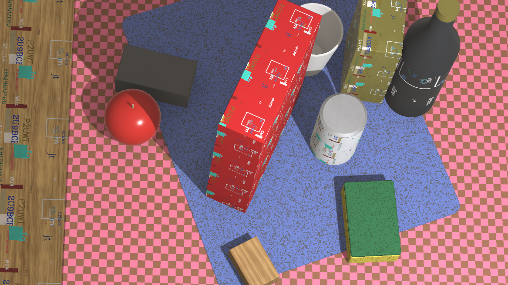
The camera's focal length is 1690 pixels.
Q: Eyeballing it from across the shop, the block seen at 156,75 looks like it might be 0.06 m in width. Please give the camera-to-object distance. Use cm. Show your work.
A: True size ≈ 6.2 cm
Opposite edges: (151, 95), (161, 52)
Size in pixels = √((161 - 151)² + (95 - 52)²) = 44 px
Distance = focal length × true size / size in pixels = 1690 × 6.2 / 44 = 238.1 cm
